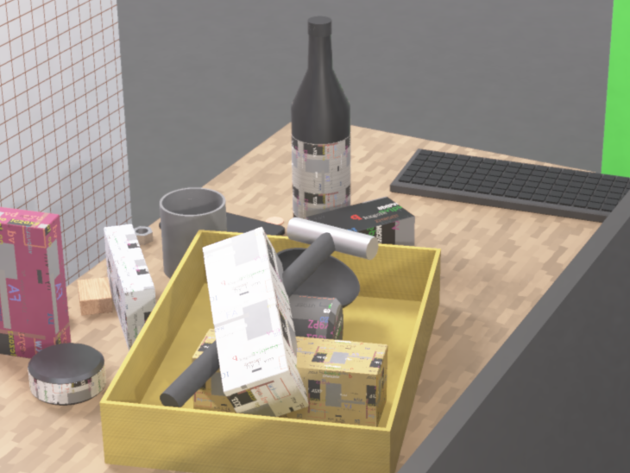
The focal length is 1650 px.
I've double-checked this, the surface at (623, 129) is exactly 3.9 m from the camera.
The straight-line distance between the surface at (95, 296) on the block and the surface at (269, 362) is 0.38 m.
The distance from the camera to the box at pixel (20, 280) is 1.85 m.
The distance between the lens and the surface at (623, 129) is 3.9 m.
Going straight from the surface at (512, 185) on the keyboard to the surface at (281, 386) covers 0.69 m.
